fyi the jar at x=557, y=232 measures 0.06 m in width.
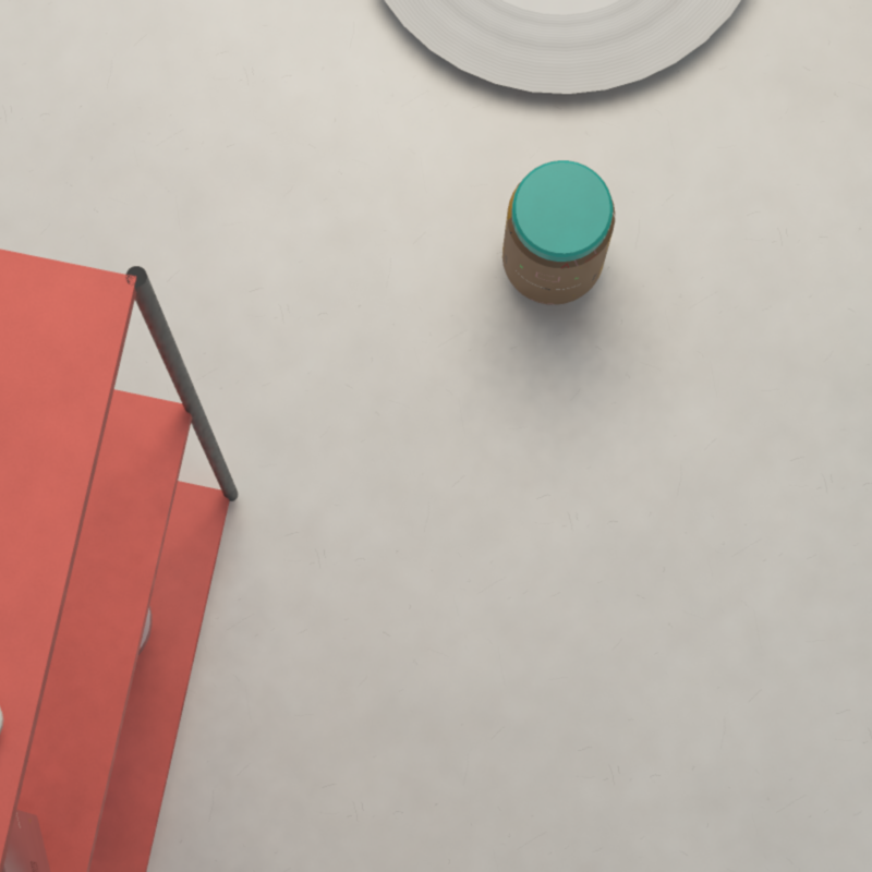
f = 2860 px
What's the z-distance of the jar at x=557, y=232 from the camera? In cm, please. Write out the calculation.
Actual size = 6.0 cm (from the question)
Edges: (506, 219), (608, 245)
Size in the image = sqrt((608 - 506)^2 + (245 - 219)^2) = 105 px
Depth = focal length * actual size / size in the image = 2860 * 6.0 / 105 = 163.4 cm
